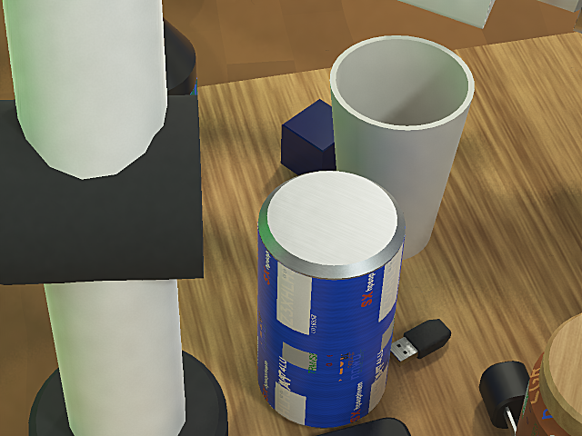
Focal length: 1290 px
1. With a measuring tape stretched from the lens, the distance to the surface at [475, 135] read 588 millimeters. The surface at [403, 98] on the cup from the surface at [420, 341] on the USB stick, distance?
100 millimeters
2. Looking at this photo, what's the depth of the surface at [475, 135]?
588 millimeters
